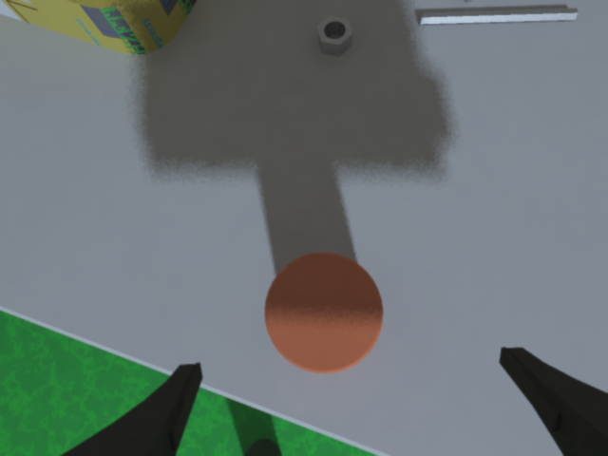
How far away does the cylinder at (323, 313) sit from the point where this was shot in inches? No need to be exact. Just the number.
4
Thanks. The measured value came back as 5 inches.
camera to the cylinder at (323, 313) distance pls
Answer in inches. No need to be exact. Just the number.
5
